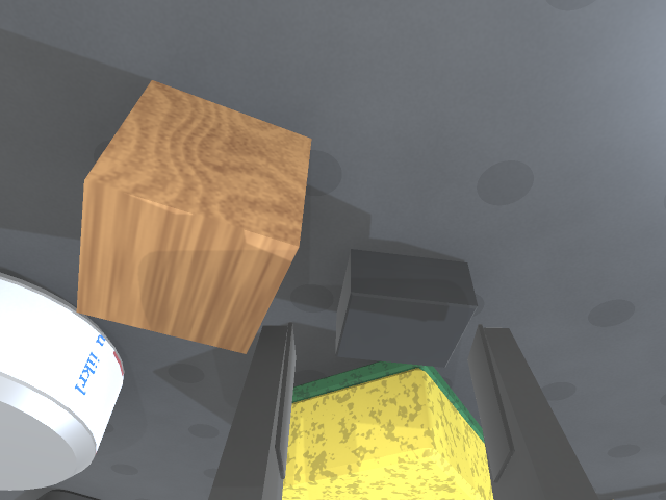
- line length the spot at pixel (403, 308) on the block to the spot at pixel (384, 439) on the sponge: 5 cm.
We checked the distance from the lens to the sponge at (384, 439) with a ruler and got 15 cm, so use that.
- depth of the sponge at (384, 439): 15 cm.
